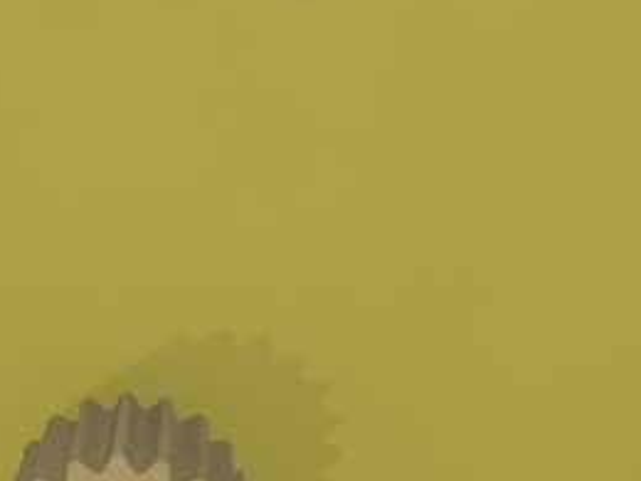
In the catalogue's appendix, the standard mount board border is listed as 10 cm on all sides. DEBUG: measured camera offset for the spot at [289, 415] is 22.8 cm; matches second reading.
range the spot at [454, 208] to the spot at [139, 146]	6.3 cm.
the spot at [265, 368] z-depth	22.3 cm.
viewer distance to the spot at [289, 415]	22.8 cm.
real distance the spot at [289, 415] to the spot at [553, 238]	6.5 cm.
